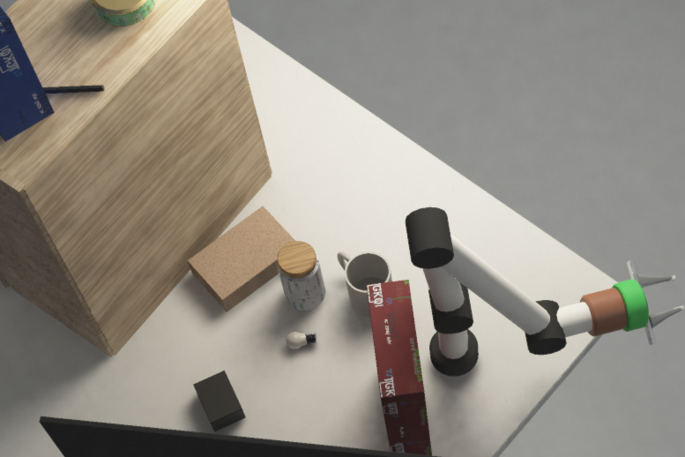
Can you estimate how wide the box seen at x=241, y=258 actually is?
11 cm
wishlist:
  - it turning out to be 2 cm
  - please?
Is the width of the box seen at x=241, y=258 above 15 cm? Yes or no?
No
